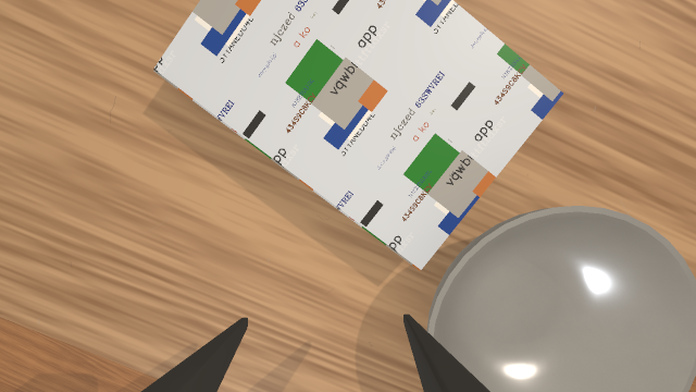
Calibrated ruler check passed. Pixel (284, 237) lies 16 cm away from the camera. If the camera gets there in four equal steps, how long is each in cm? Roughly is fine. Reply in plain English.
Going by the figure you gave, it's 4 cm.

